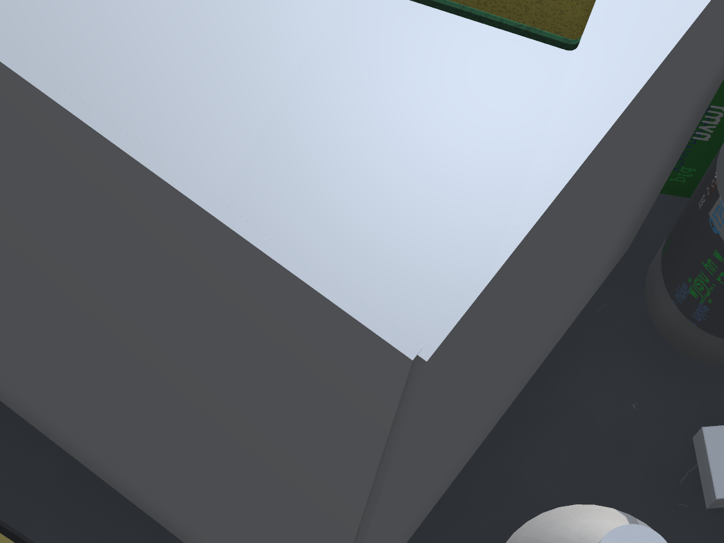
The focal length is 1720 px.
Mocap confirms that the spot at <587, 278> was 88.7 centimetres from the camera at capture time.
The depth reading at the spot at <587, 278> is 88.7 centimetres.
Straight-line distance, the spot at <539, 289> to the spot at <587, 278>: 20.6 centimetres.
